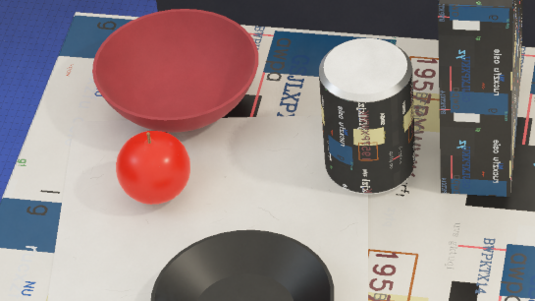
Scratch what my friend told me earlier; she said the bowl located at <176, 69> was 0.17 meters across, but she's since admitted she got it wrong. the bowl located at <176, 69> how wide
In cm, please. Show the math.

Depth ≈ 178.5 cm
Opposite edges: (92, 70), (256, 70)
Size in the image = 256 - 92 = 164 px
Focal length ≈ 2120 px
True size = depth × size in the image / focal length = 178.5 × 164 / 2120 = 13.8 cm
